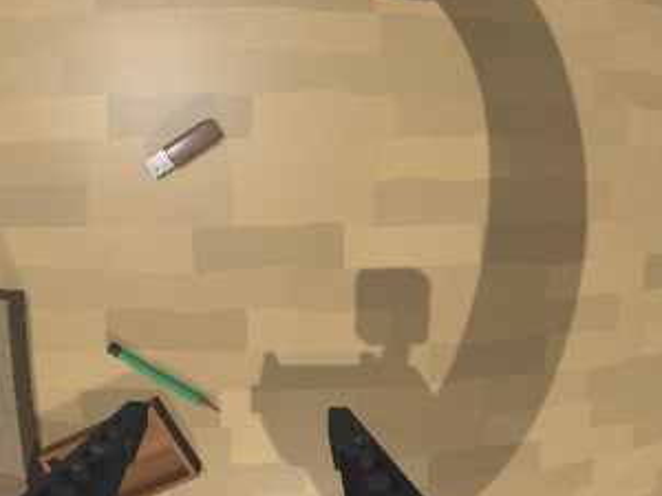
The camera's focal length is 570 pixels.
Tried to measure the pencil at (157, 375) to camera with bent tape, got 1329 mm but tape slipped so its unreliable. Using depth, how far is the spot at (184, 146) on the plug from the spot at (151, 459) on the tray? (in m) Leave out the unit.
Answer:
0.22
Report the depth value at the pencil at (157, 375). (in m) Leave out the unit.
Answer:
0.359
